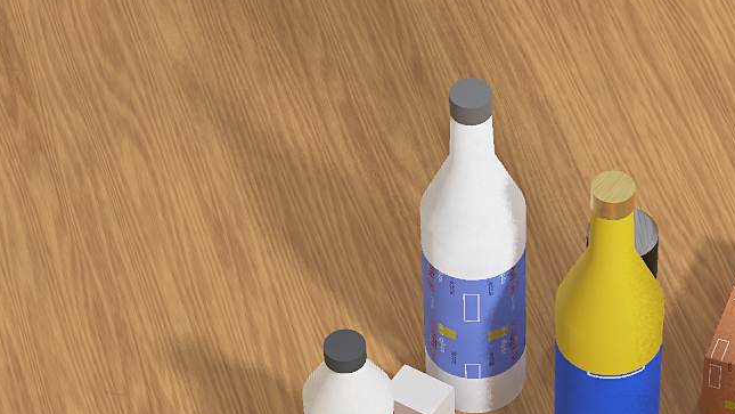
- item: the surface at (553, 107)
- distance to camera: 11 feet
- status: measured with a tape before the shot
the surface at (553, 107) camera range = 11 feet
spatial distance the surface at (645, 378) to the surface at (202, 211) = 2 feet
